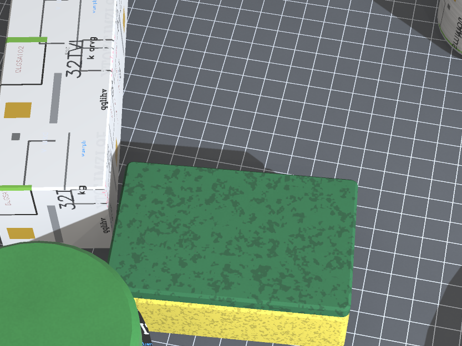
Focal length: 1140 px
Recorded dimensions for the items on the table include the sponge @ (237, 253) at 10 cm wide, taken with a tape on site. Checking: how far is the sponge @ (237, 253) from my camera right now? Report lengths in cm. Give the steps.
Actual span = 10.0 cm, as given
Edges: (110, 244), (353, 265)
Span in the image = √((353 - 110)² + (265 - 244)²) = 244 px
Distance = focal length · actual span / span in the image = 1140 · 10.0 / 244 = 46.7 cm
